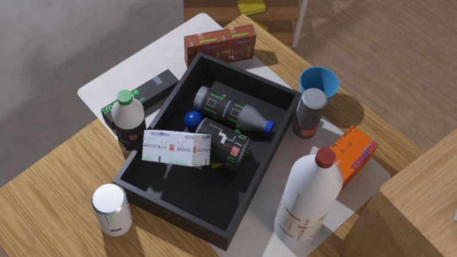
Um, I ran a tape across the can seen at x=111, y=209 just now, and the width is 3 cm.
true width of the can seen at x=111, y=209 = 3 cm.
